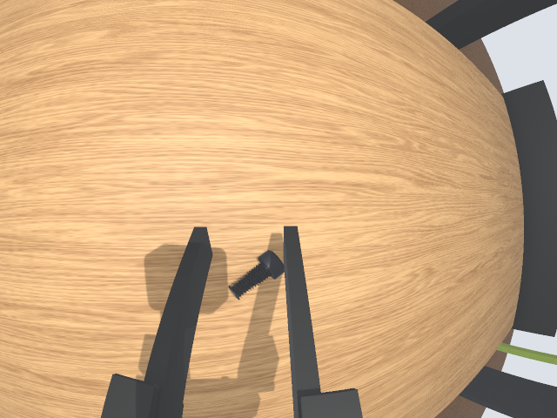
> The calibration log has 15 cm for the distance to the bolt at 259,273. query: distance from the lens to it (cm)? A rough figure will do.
15
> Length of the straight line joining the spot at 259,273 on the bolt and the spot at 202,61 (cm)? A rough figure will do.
16
